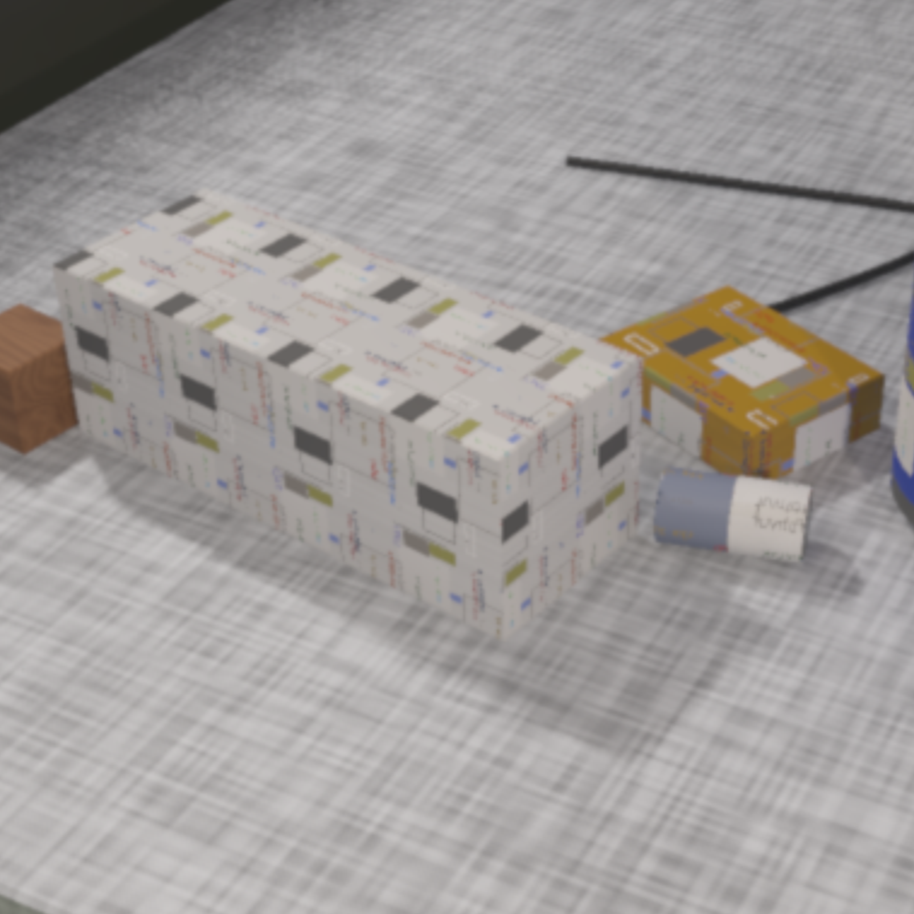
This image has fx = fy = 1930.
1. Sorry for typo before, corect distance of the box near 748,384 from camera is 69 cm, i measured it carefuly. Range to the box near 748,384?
69 cm
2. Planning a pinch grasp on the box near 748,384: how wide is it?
9.1 cm
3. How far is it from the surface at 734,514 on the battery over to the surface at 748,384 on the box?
7.3 cm
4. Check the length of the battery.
5 cm
